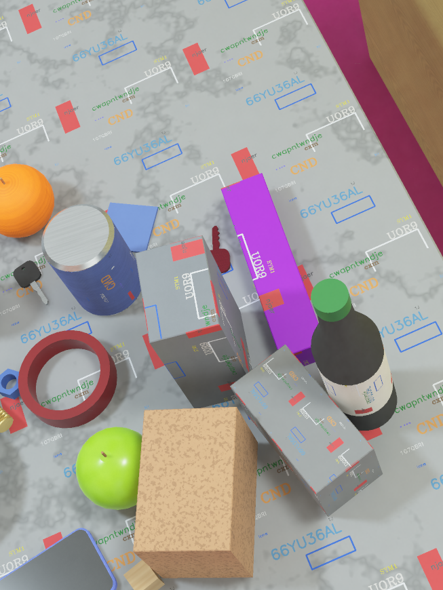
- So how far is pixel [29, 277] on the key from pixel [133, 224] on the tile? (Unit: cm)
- About 12.4 cm.
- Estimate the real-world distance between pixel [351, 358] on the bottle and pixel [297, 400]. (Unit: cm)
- About 10.2 cm apart.
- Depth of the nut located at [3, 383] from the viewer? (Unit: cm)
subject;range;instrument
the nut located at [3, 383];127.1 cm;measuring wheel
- The stated value is 127.1 cm.
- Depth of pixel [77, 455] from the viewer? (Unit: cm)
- 122.6 cm.
